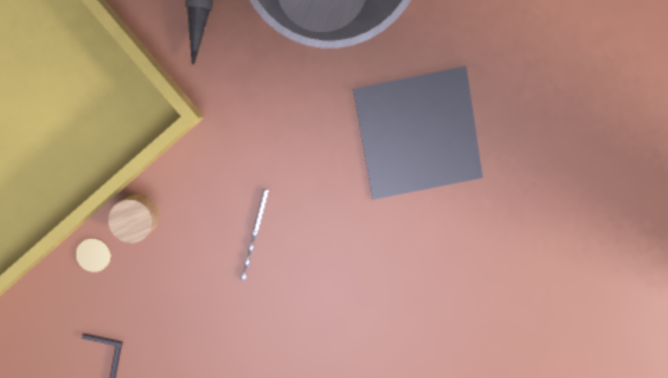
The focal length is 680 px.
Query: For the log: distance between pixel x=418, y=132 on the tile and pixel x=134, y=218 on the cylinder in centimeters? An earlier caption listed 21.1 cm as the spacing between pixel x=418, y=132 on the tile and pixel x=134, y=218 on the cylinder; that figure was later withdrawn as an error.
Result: 16.3 cm.
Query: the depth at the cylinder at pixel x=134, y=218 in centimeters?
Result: 36.2 cm.
